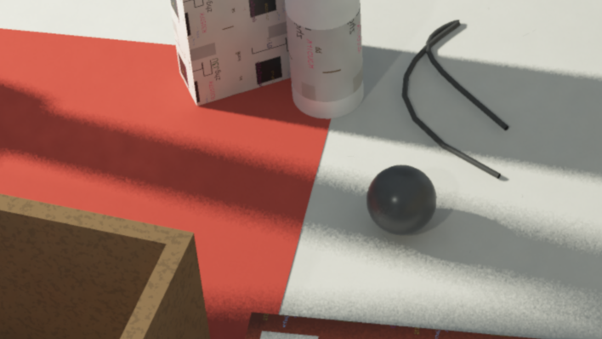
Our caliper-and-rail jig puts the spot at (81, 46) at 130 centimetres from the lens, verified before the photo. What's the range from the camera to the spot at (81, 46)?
130 centimetres.
